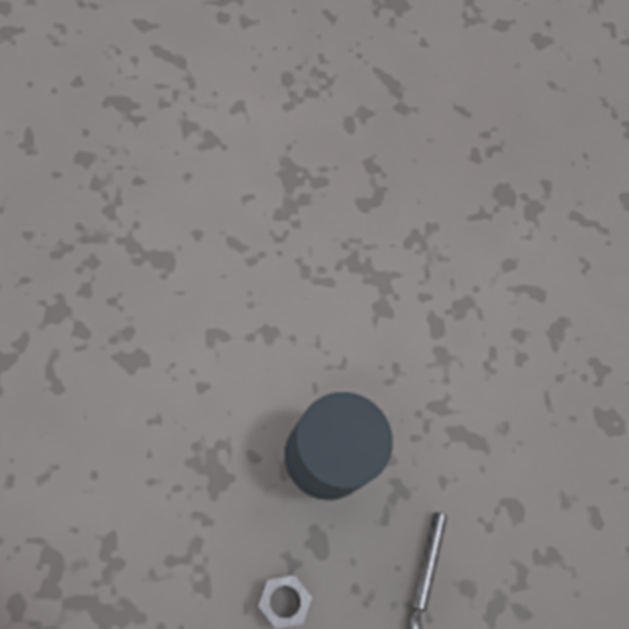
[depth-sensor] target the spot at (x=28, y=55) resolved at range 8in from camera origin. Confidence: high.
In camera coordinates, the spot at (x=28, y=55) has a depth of 8in.
